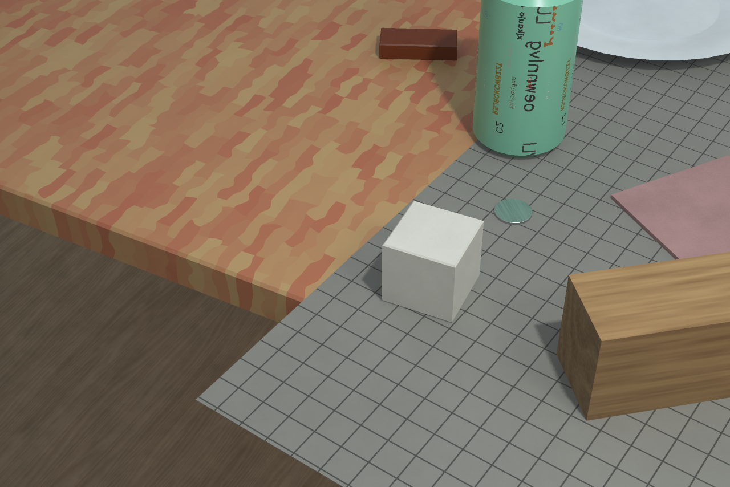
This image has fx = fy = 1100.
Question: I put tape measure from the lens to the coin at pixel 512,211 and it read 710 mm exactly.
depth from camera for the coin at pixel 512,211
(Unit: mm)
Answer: 710 mm

